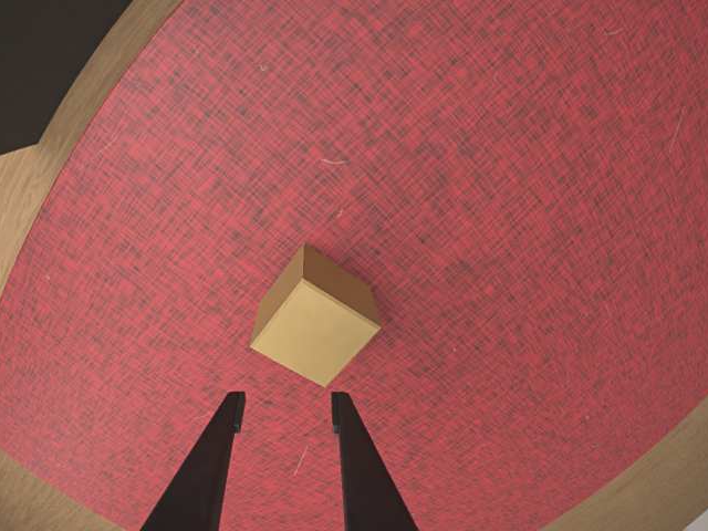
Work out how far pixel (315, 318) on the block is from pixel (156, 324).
12.3 cm.
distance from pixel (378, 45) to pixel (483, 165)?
9 cm.
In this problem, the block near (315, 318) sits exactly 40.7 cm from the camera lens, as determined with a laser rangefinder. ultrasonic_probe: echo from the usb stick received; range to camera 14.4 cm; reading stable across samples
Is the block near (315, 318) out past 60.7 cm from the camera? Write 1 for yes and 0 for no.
0
